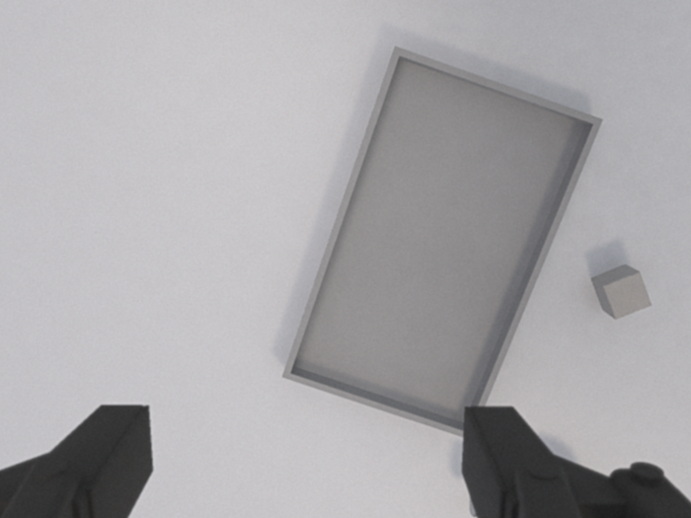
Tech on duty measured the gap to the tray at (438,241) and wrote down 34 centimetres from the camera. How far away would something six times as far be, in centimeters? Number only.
204
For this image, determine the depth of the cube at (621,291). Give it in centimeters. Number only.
32.6
